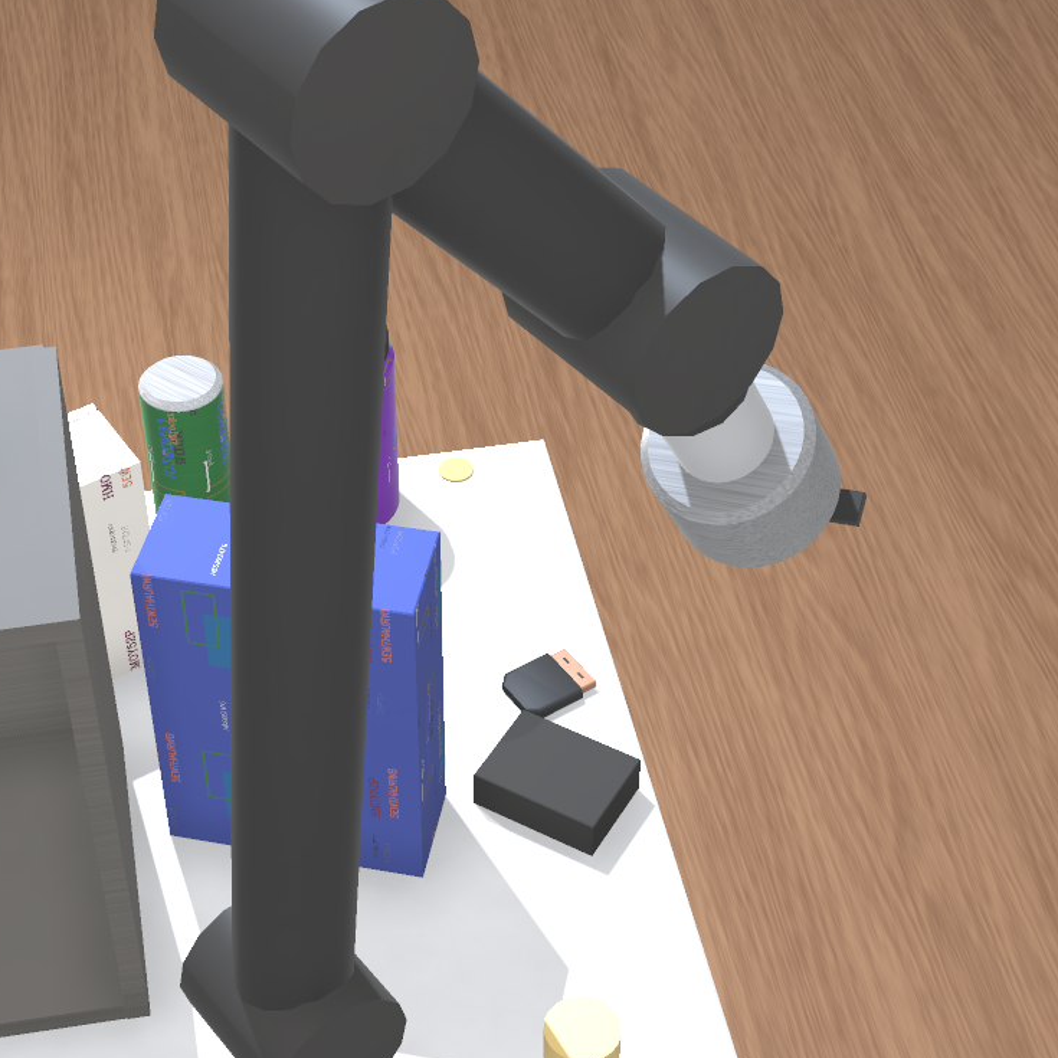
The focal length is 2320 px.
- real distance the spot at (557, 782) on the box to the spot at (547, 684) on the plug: 0.09 m.
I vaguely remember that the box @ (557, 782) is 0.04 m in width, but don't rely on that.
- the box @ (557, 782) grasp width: 0.08 m.
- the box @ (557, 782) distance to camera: 1.34 m.
